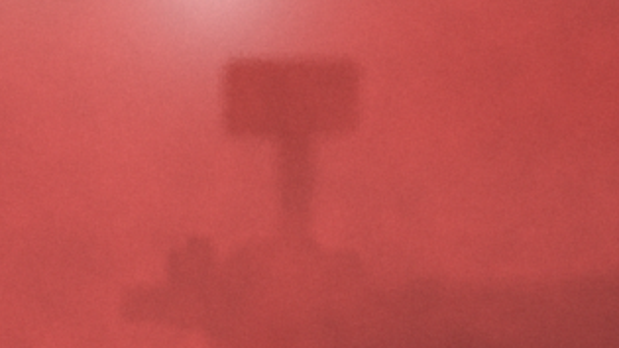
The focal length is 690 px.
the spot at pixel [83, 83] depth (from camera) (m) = 0.3
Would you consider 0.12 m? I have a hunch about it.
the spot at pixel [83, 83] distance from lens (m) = 0.3
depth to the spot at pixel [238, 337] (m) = 0.33
